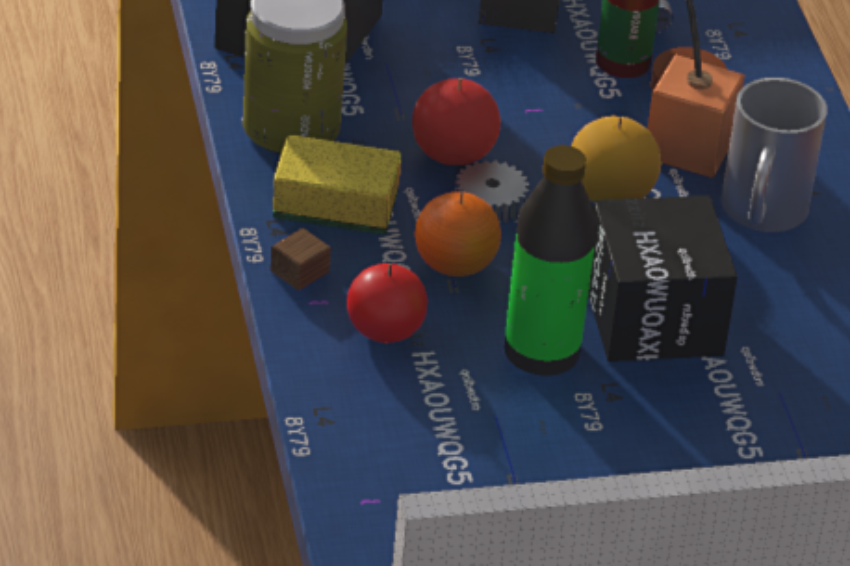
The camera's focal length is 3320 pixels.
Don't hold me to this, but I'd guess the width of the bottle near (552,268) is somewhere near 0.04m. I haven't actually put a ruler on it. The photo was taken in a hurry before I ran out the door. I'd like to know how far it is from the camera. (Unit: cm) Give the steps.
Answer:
True span ≈ 5.6 cm
Edges: (514, 255), (591, 264)
Apparent span = √((591 - 514)² + (264 - 255)²) = 78 px
Distance = focal length × true span / apparent span = 3320 × 5.6 / 78 = 238.4 cm
